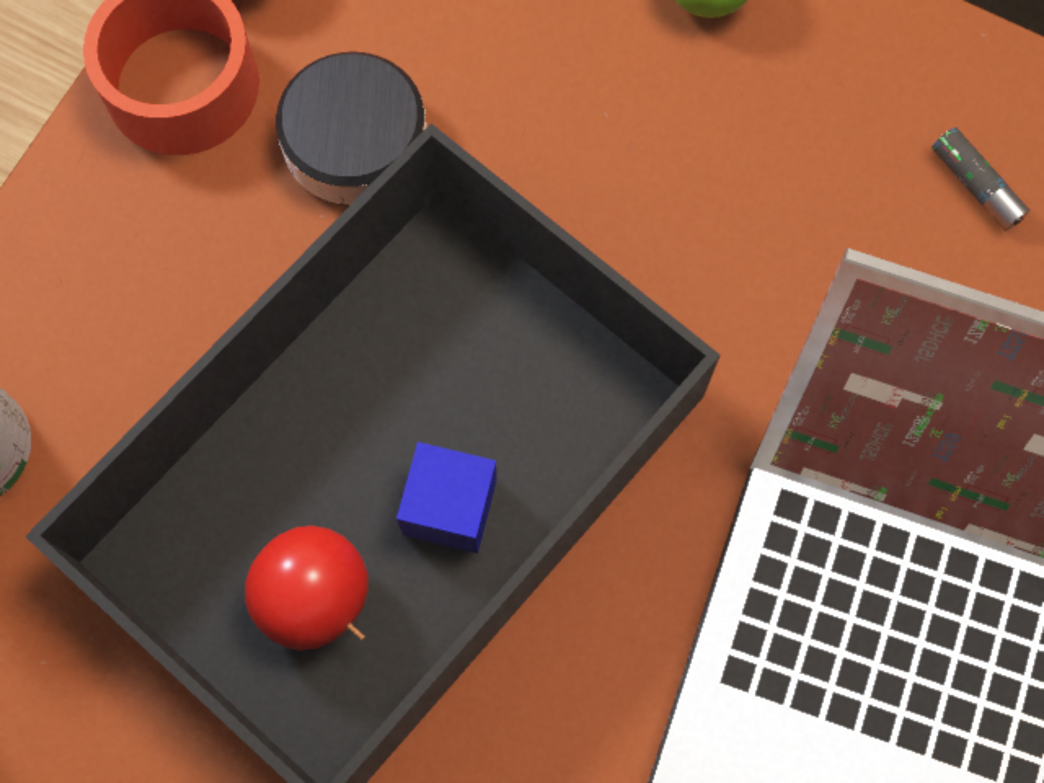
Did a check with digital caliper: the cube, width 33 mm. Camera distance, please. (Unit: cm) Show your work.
Real size ≈ 3.3 cm (as stated)
Edges: (406, 487), (488, 507)
Size in pixels = √((488 - 406)² + (507 - 487)²) = 84 px
Focal length ≈ 1530 px
Depth = focal length × real size / size in pixels = 1530 × 3.3 / 84 = 60.1 cm
